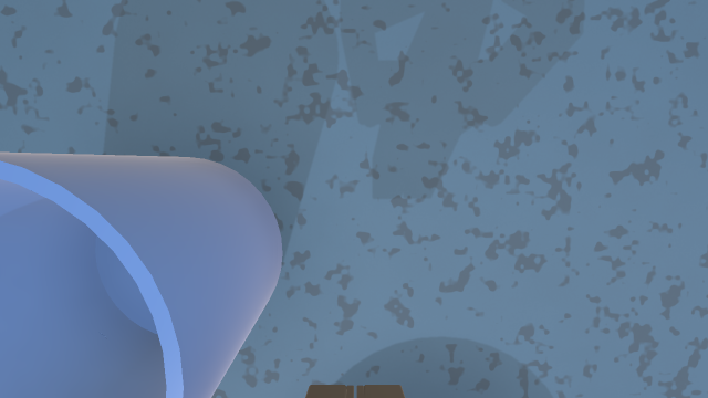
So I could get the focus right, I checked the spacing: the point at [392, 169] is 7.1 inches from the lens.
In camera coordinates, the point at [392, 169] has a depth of 7.1 inches.
